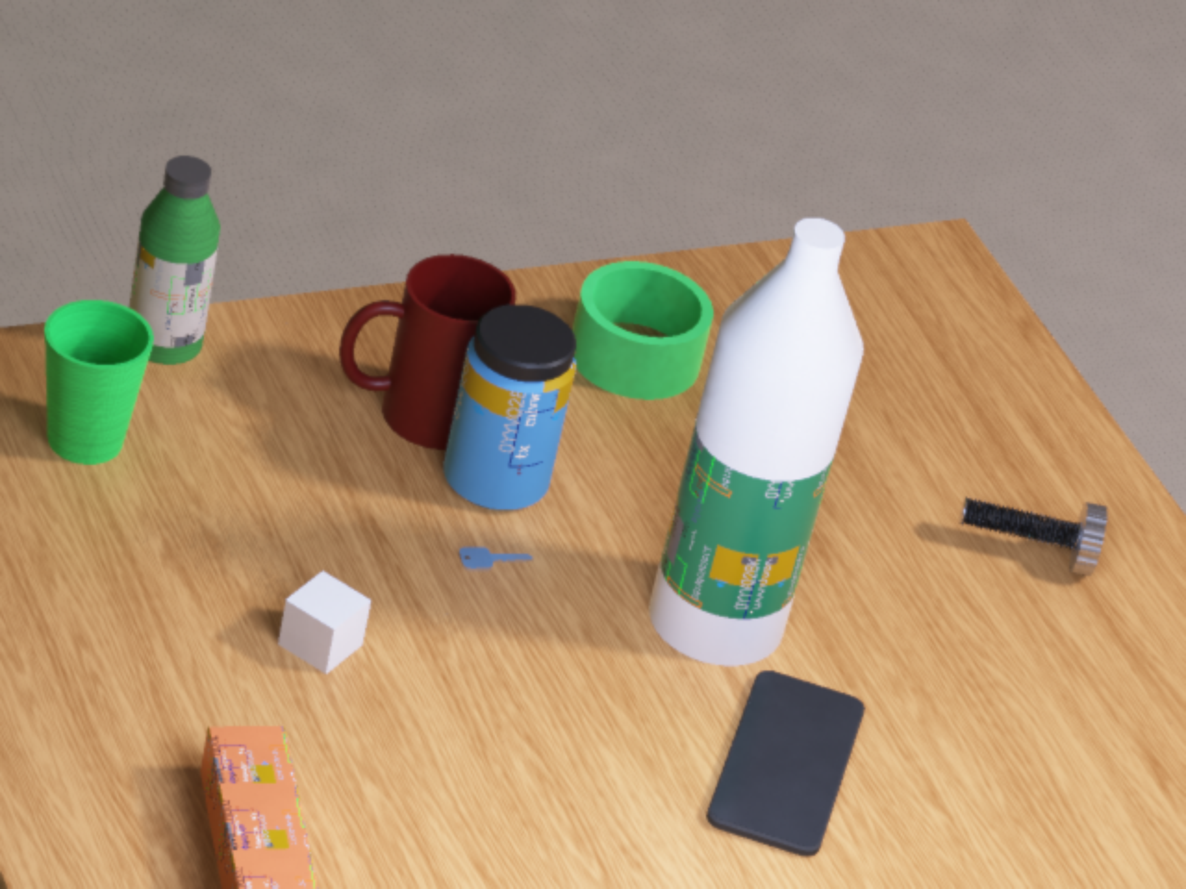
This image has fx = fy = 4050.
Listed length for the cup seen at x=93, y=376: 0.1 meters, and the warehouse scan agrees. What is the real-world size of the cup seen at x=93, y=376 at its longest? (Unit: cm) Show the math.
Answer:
Real span = 10.0 cm (as stated)
Answer: 10.0 cm
